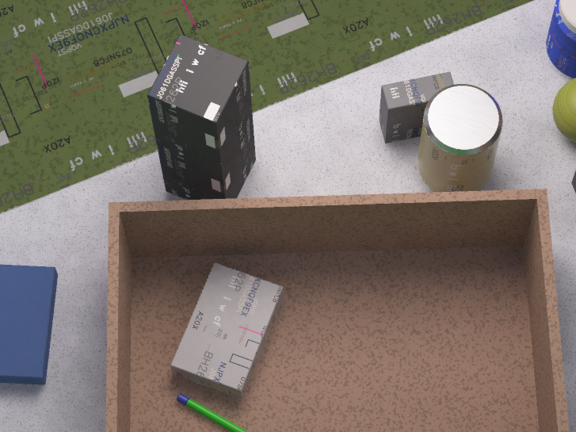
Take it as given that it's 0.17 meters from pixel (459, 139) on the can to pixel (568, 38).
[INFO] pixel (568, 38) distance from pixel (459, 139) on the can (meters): 0.17
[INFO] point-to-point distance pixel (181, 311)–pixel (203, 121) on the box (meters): 0.23
